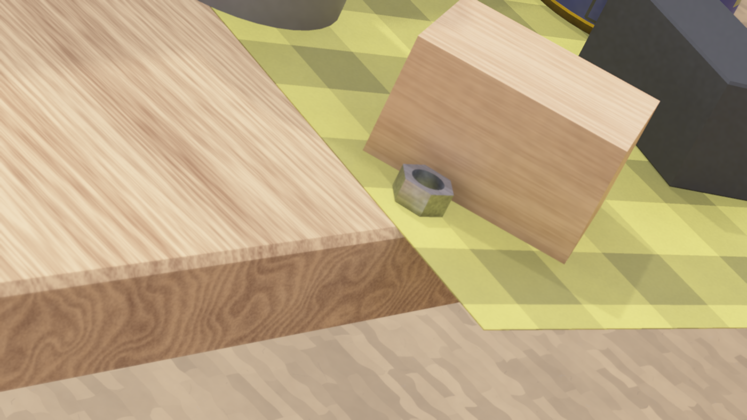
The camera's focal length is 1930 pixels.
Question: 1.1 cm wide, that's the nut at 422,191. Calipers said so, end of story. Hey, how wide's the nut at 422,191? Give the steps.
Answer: Actual size = 1.1 cm (your figure)
There's nothing to calculate: the width is 1.1 cm.
